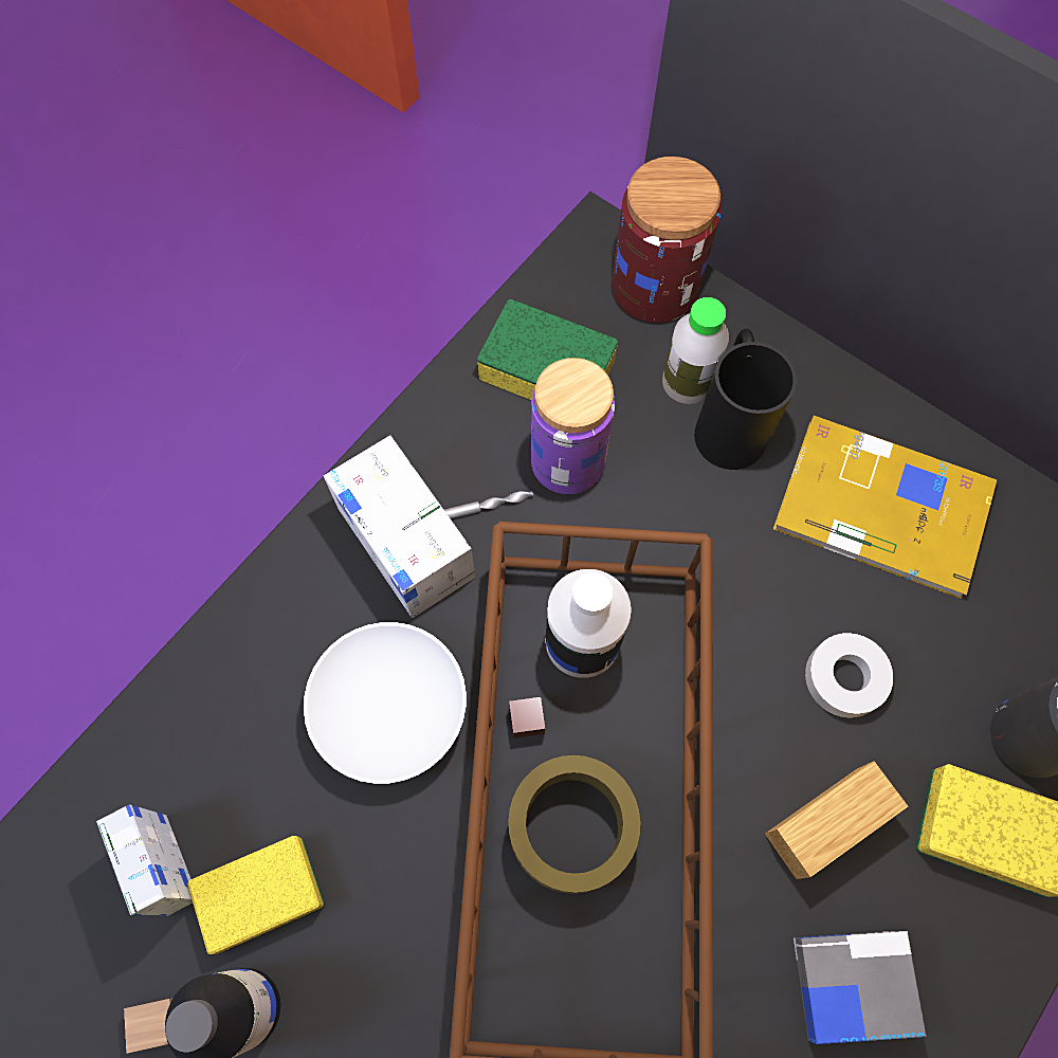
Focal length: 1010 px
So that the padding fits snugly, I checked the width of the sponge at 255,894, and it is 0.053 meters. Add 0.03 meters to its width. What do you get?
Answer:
0.083 meters
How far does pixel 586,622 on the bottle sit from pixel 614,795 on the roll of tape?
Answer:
0.128 meters
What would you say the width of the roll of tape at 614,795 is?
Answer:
0.091 meters
